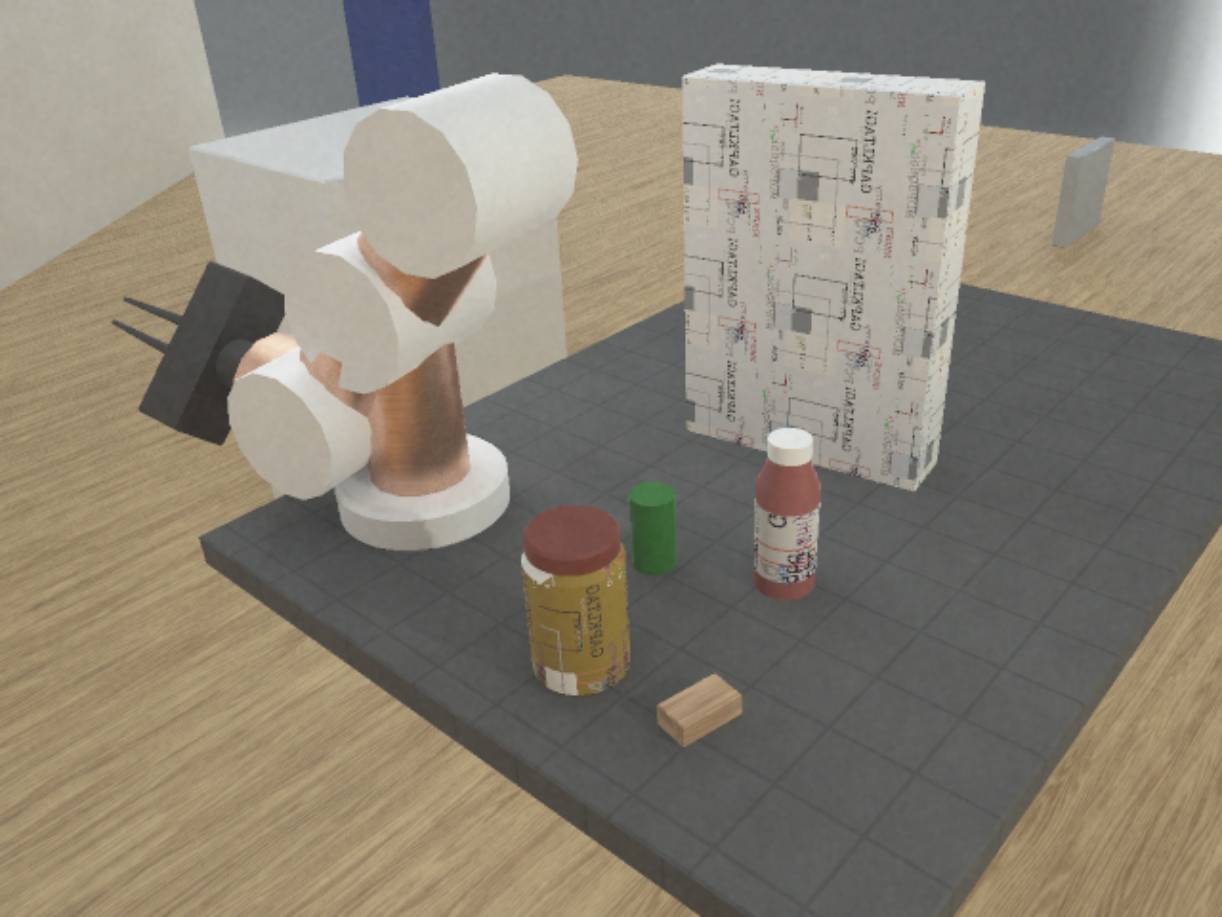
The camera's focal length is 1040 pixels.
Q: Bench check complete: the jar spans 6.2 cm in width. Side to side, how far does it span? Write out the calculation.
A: Real size ≈ 6.2 cm (your figure)
No estimate is needed, so the answer is 6.2 cm.
